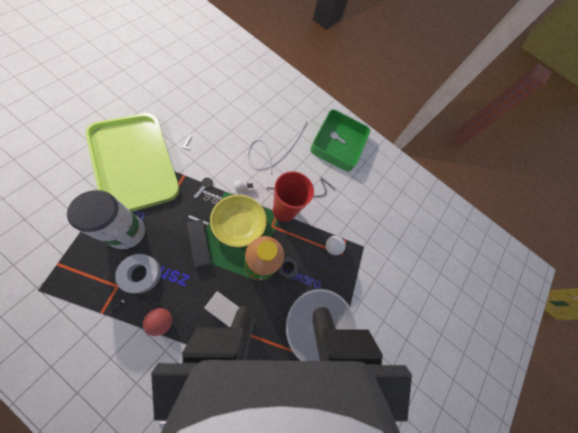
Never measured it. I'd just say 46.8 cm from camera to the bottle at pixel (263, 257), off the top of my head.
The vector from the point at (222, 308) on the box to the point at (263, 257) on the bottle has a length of 10 cm.
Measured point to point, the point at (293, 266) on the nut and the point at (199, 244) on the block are 18.7 cm apart.
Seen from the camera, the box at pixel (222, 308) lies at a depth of 38 cm.
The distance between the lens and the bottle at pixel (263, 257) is 37.5 cm.
